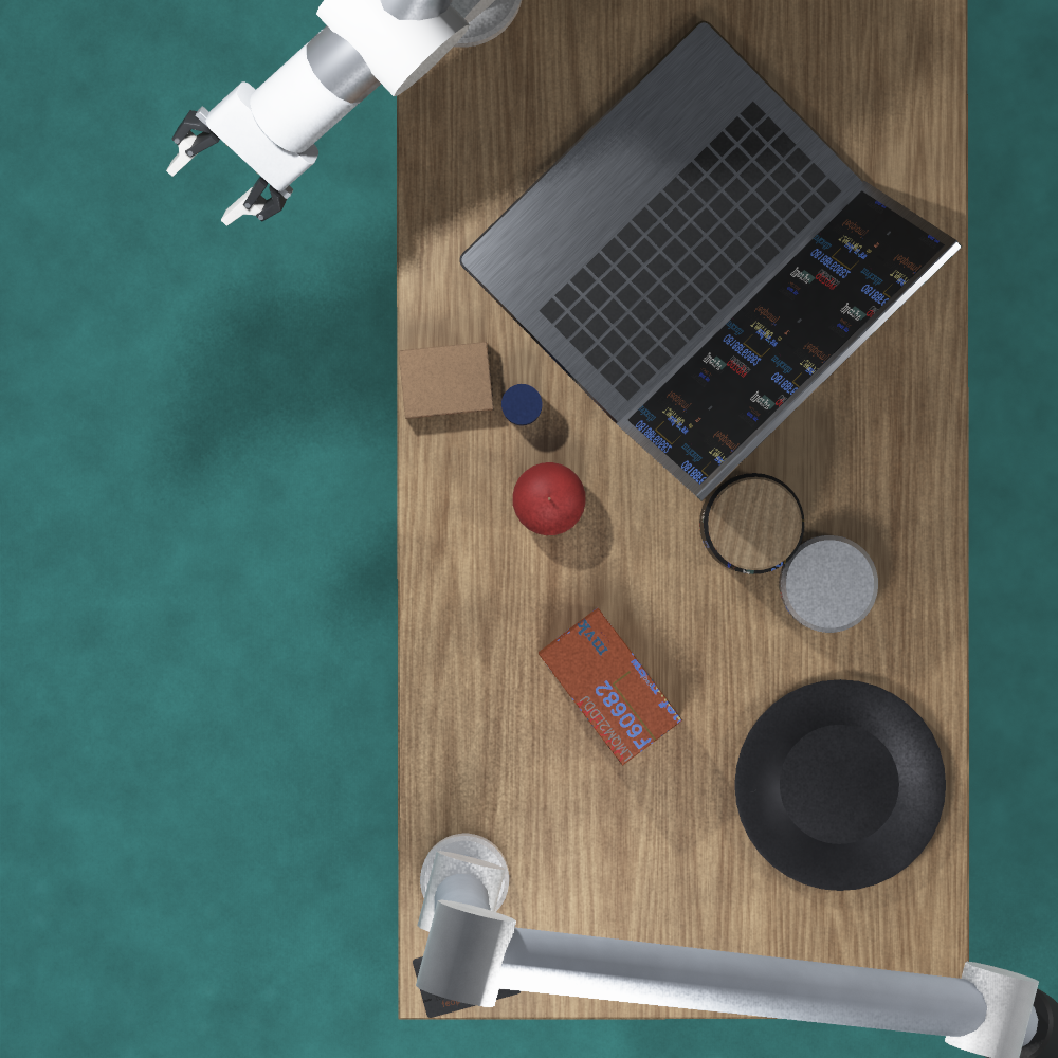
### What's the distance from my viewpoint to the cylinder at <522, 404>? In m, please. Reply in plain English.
The range from the camera to the cylinder at <522, 404> is 3.38 metres.

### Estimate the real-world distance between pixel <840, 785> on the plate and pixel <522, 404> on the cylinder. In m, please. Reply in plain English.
Taking depth into account, pixel <840, 785> on the plate and pixel <522, 404> on the cylinder are 0.44 metres apart.

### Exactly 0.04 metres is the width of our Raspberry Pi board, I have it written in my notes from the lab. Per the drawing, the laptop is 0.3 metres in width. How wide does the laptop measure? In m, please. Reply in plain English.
The width of the laptop is 0.3 metres.

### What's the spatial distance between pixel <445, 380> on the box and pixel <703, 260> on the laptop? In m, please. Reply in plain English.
Measured point to point, pixel <445, 380> on the box and pixel <703, 260> on the laptop are 0.25 metres apart.

